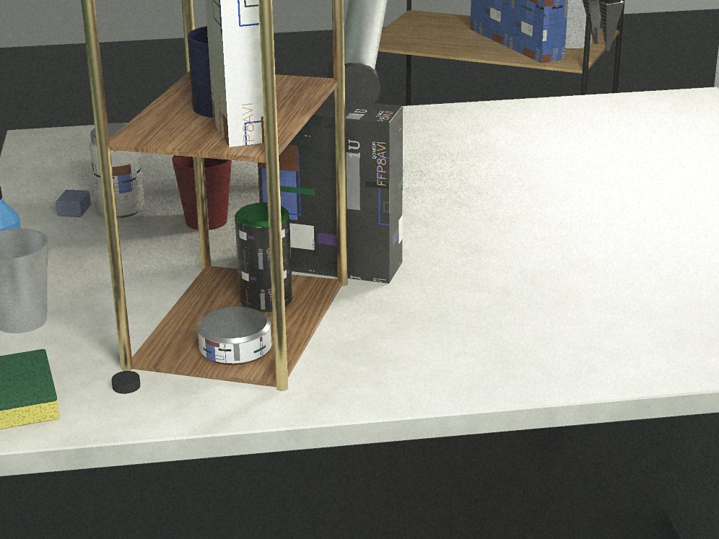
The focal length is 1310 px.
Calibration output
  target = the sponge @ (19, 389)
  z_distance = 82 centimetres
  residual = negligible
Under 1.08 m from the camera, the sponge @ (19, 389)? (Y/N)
Y
